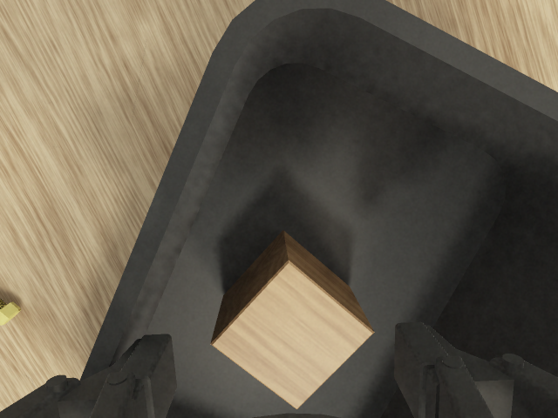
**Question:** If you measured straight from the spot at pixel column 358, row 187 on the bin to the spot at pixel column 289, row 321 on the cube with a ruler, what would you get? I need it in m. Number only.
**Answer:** 0.07

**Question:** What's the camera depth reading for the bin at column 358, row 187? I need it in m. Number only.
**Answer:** 0.17

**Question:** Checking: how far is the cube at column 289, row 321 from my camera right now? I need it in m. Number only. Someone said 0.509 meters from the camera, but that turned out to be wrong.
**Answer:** 0.136

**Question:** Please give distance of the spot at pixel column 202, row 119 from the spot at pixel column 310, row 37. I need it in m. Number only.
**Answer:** 0.049

